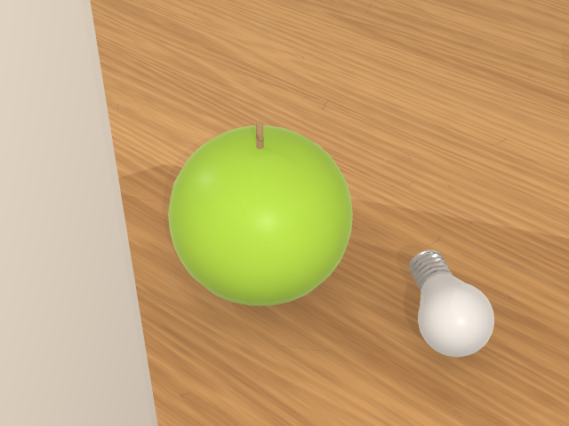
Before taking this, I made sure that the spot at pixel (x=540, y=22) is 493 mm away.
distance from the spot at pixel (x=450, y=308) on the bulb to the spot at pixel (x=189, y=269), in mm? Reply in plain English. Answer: It comes to 94 mm.
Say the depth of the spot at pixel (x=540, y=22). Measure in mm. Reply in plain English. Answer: No need to estimate: it's 493 mm.
